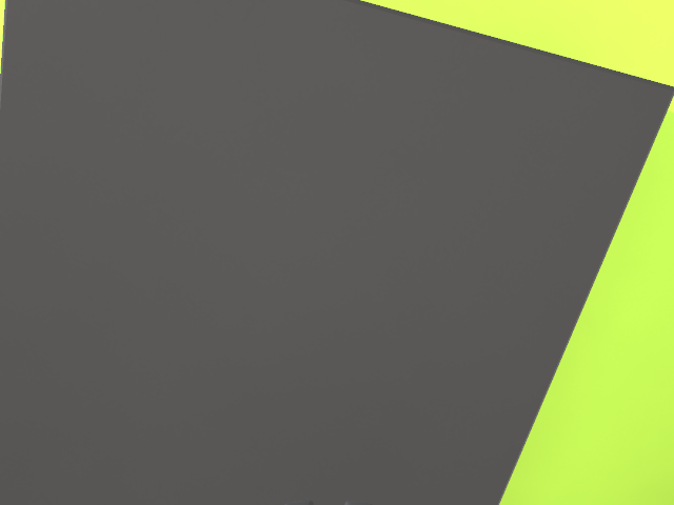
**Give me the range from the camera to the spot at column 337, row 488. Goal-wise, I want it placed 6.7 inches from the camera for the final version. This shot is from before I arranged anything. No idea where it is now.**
Somewhere near 5.5 inches.

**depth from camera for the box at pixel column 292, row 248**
Its depth is about 4.7 inches.

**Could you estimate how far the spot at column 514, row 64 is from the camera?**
It's 4.3 inches away.

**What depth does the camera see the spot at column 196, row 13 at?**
Close to 4.1 inches.

